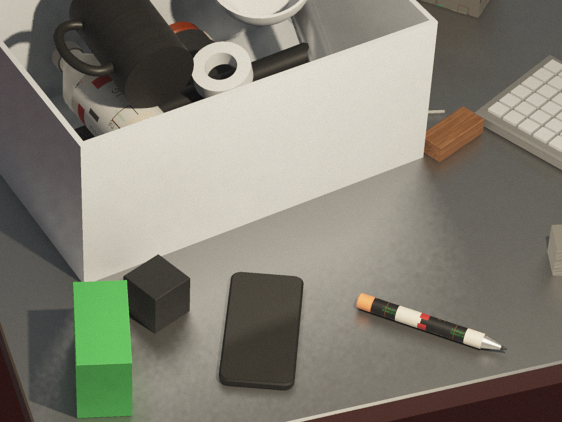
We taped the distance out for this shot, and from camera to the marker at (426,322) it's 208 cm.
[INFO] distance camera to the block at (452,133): 227 cm
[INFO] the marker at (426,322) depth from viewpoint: 208 cm
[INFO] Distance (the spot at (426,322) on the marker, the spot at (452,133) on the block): 26 cm
